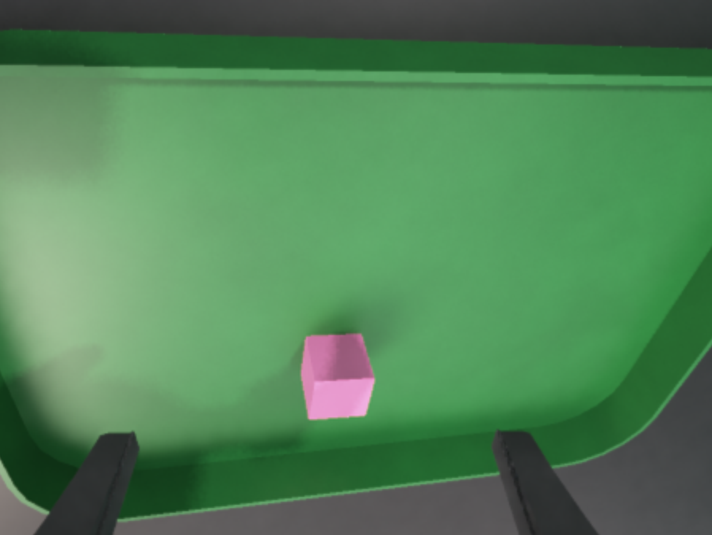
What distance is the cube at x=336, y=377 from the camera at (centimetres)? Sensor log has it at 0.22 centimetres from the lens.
About 18.9 centimetres, going by the photo. Is 0.22 centimetres a typo?

